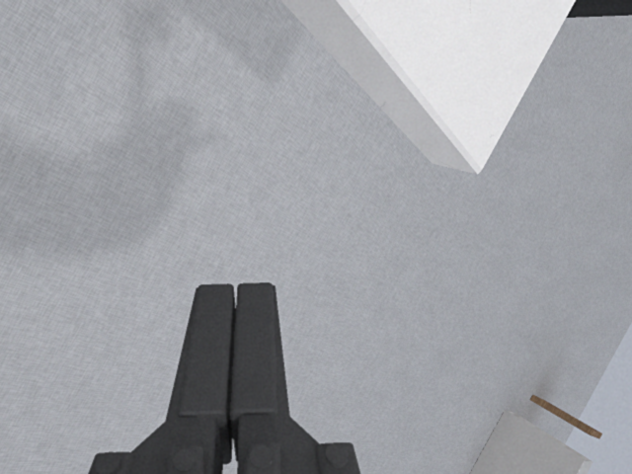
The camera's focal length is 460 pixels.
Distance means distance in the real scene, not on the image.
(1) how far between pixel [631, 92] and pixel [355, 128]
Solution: 1731mm
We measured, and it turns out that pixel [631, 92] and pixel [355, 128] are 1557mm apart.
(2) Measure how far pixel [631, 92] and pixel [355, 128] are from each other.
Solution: 1557mm
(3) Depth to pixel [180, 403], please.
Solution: 91mm
